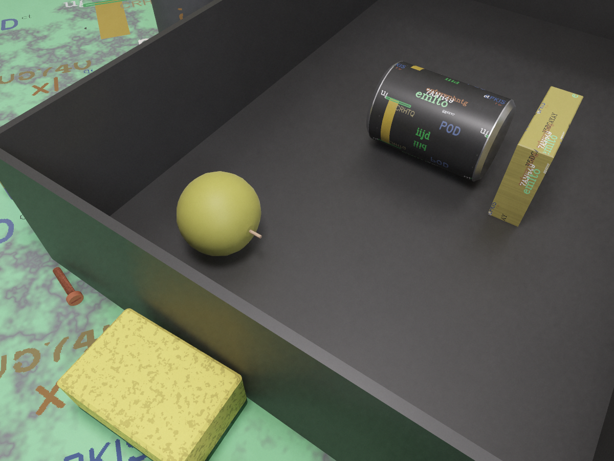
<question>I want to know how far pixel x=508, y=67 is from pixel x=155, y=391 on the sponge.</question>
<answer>50.4 centimetres or so.</answer>
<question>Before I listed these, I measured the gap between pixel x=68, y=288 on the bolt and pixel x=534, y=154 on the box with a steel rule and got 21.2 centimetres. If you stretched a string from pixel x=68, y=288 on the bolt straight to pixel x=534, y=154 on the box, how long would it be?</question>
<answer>I get 21.2 centimetres.</answer>
